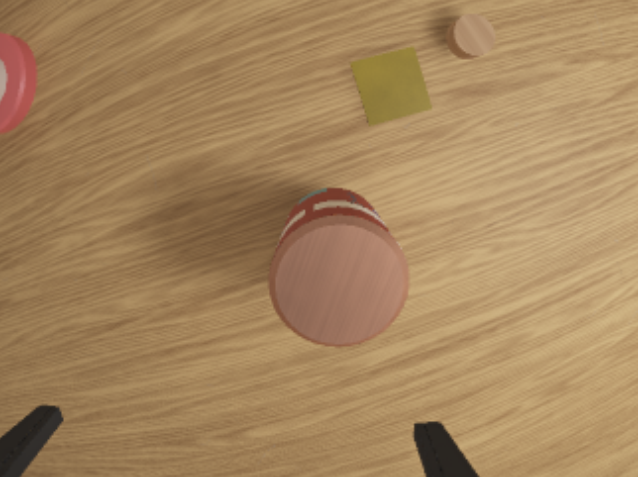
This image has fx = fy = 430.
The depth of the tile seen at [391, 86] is 29.2 centimeters.
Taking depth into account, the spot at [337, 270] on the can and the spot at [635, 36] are 34.2 centimeters apart.
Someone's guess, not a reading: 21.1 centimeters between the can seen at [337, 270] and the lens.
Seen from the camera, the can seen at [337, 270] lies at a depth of 21.4 centimeters.
